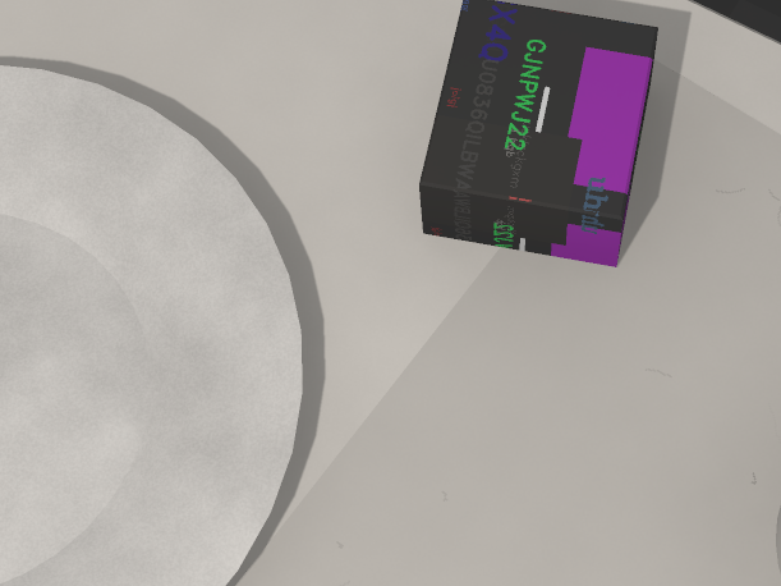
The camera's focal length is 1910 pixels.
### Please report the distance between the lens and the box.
53.5 centimeters

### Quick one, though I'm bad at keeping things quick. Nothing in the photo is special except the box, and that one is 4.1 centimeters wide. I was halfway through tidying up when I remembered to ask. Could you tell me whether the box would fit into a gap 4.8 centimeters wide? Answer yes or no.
yes

